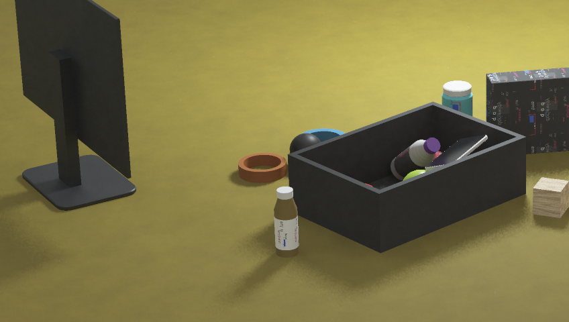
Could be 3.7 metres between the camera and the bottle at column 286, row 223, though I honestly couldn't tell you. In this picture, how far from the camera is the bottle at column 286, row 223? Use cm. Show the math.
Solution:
True span: about 4.3 cm
Edge pixels: (274, 222), (297, 221)
Apparent span = sqrt((297 - 274)^2 + (222 - 221)^2) = 23 px
Focal length: about 2270 px
Distance from the camera = focal length * true span / apparent span = 2270 * 4.3 / 23 = 424.4 cm
